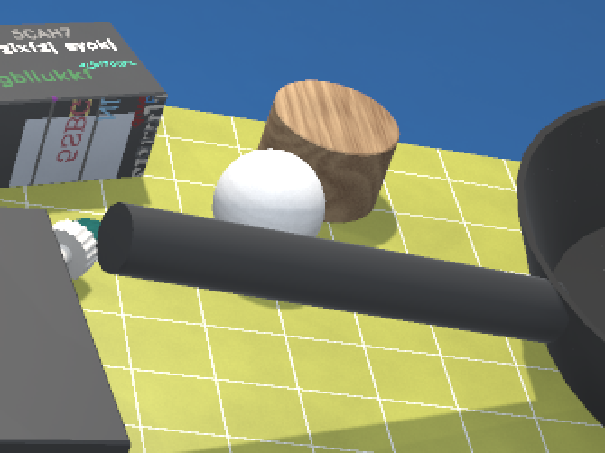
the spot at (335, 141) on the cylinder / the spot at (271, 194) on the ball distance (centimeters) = 5.4
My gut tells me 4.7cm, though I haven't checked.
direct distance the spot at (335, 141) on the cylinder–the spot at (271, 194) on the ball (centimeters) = 5.4
